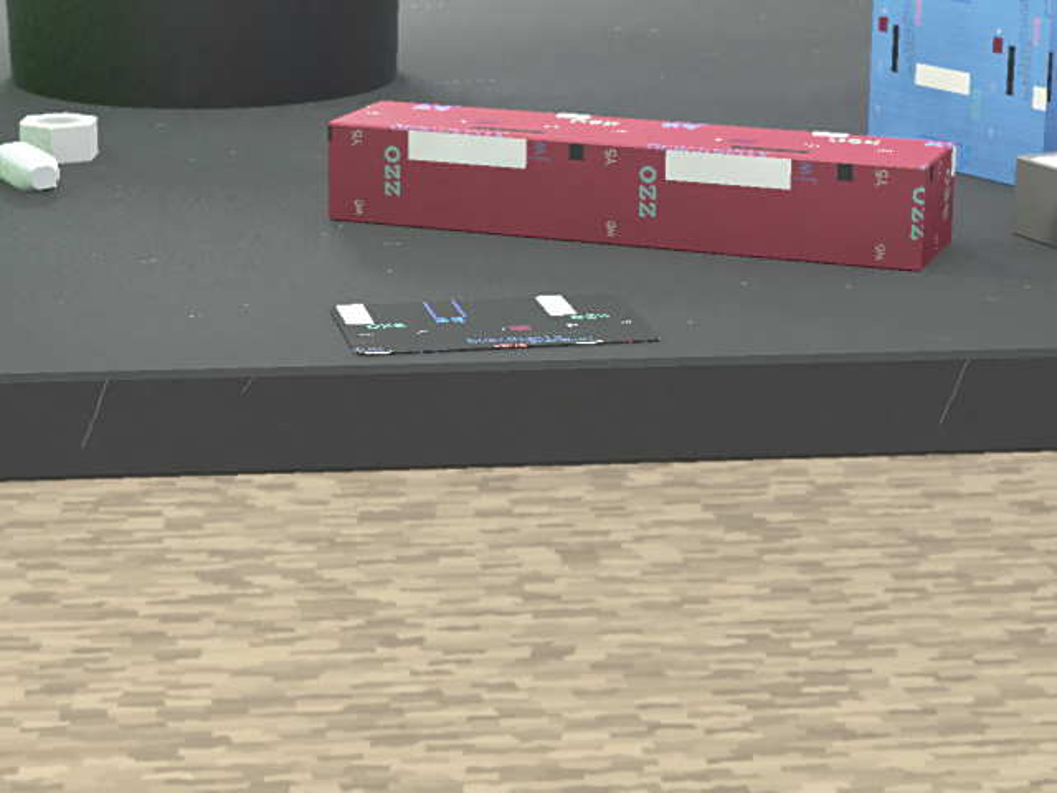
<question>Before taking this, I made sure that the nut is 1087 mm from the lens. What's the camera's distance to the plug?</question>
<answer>1028 mm</answer>
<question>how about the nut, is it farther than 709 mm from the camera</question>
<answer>yes</answer>
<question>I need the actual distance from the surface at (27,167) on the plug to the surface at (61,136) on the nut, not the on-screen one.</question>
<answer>61 mm</answer>
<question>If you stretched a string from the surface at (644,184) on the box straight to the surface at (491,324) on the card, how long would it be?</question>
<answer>122 mm</answer>
